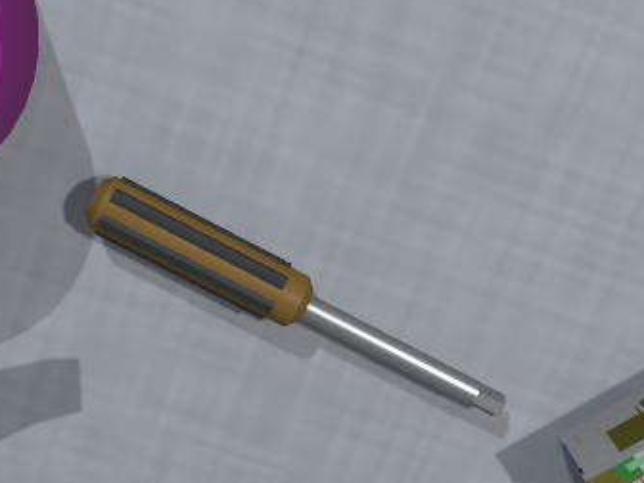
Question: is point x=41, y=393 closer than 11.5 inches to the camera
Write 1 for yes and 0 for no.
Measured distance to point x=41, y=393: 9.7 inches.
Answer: 1

